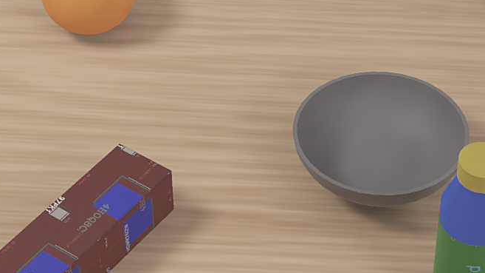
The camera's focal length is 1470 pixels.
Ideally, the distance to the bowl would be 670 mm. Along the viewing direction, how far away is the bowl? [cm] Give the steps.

Real size ≈ 12.1 cm
Edges: (294, 139), (469, 139)
Size in the image = 469 − 294 = 175 px
Depth = focal length × real size / size in the image = 1470 × 12.1 / 175 = 101.6 cm
